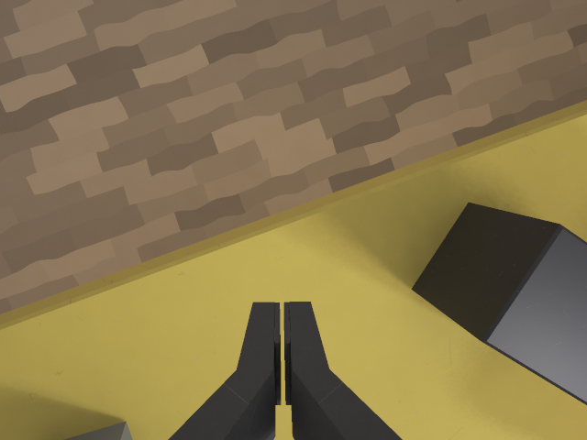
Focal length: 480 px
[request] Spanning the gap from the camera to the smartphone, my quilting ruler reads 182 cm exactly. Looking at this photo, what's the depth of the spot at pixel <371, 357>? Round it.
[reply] 26 cm
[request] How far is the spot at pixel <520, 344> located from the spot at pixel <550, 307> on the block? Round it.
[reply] 2 cm
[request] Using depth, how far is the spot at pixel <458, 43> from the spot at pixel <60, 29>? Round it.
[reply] 69 cm
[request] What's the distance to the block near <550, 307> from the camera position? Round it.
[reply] 19 cm
